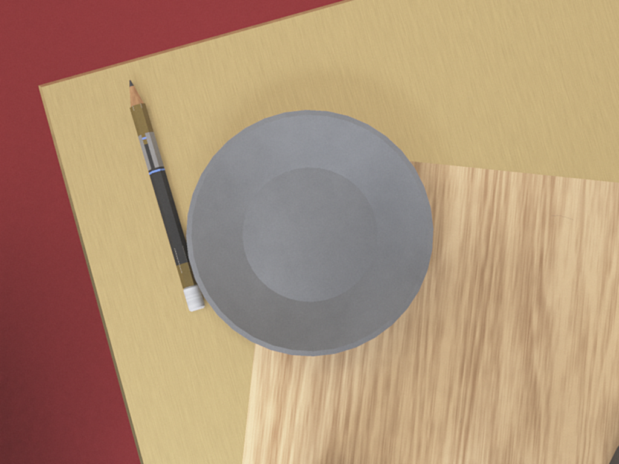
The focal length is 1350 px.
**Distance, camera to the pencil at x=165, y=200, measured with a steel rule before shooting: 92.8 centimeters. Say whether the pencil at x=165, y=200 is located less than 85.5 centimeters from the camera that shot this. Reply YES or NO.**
NO

